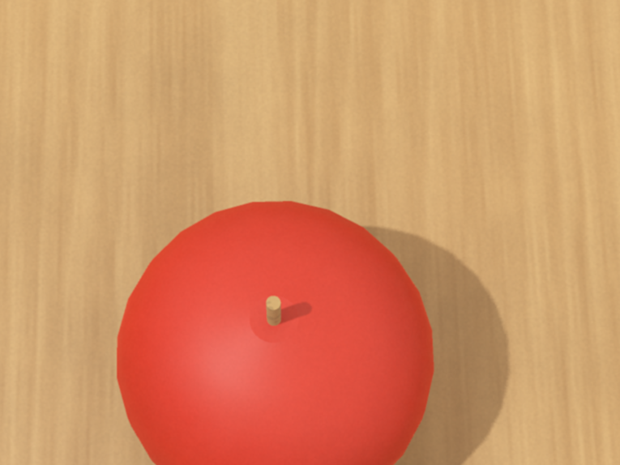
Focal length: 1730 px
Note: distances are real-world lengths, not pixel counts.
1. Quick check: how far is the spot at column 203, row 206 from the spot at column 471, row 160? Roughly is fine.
The straight-line distance between the spot at column 203, row 206 and the spot at column 471, row 160 is 6 centimeters.
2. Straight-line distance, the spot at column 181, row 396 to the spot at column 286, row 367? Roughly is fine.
As the crow flies, the spot at column 181, row 396 to the spot at column 286, row 367 is 2 centimeters.
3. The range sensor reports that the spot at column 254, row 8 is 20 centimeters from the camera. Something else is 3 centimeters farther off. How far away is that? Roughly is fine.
It works out to 23 centimeters.
